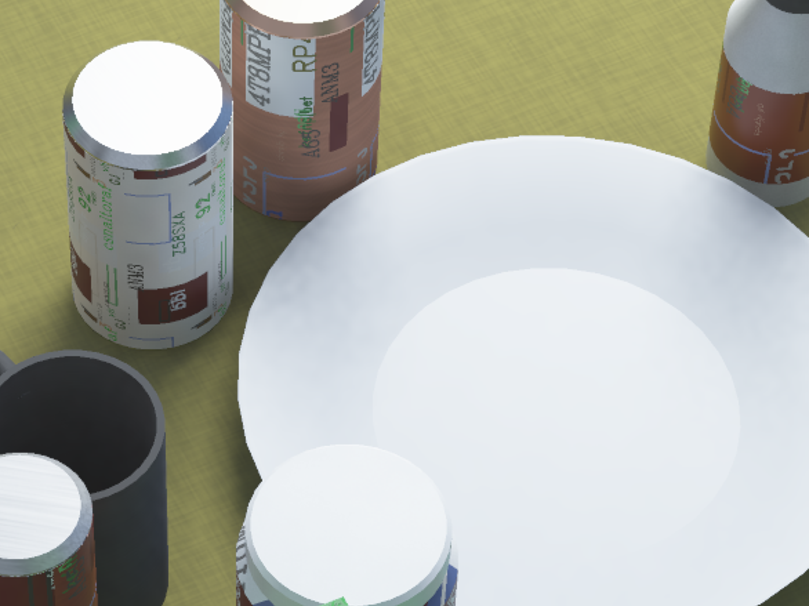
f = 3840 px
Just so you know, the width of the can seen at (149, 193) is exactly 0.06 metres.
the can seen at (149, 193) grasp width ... 0.06 metres
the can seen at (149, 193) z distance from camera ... 1.37 metres
